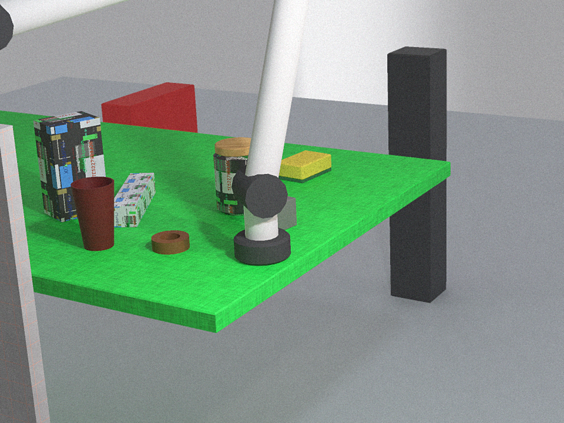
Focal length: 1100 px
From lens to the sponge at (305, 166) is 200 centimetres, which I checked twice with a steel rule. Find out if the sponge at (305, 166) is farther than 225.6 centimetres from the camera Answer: no
